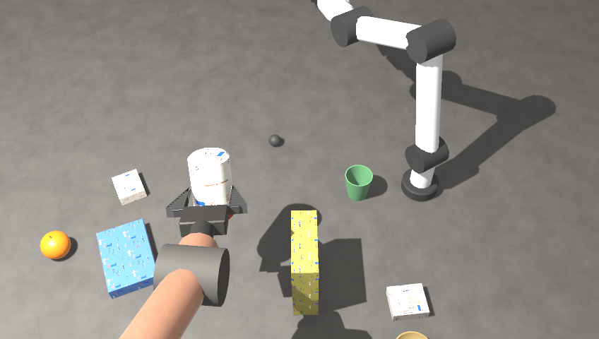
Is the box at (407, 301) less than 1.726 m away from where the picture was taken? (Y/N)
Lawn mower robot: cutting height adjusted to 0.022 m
Y.
